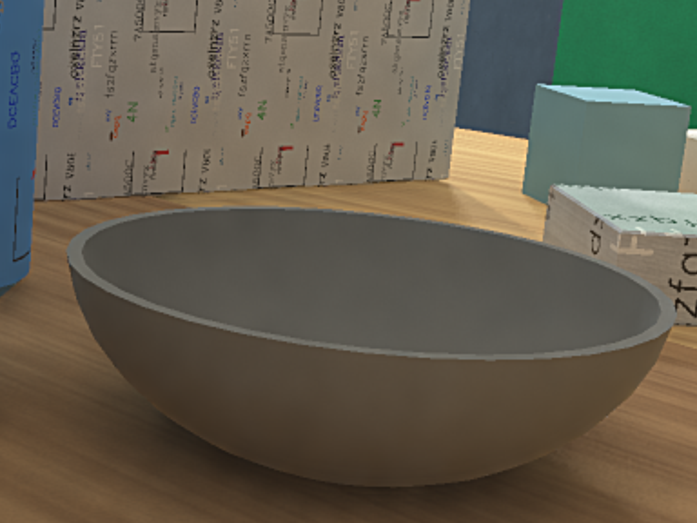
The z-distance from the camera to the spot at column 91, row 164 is 21.2 in.
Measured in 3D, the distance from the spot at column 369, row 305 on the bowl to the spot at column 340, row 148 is 9.7 in.
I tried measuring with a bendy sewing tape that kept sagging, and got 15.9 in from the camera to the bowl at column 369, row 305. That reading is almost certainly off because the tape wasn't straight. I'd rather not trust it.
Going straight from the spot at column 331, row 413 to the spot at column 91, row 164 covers 11.4 in.
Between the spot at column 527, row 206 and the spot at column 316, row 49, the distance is 4 in.
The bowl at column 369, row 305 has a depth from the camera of 14.6 in.
